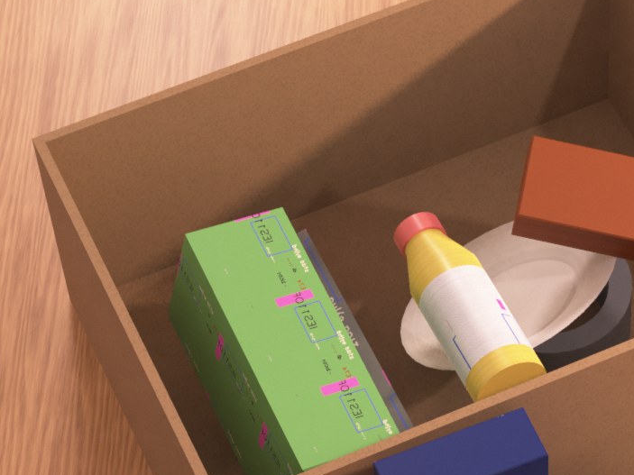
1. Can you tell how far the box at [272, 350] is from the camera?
Approx. 1.65 meters
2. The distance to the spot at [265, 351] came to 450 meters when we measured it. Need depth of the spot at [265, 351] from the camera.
I think there's been a mix-up: it looks like 1.65 meters, not 450 meters.
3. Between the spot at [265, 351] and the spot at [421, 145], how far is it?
Approx. 0.3 meters
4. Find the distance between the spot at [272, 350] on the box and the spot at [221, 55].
Approx. 0.4 meters
